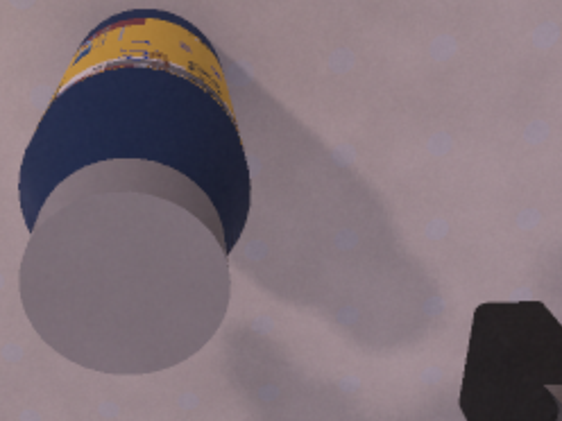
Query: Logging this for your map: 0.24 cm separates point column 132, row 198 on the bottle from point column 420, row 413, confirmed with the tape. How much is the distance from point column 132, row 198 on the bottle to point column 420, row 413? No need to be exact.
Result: Roughly 19 cm. The 0.24 cm figure must have the wrong number or unit.
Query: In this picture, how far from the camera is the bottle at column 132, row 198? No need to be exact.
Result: 10 cm
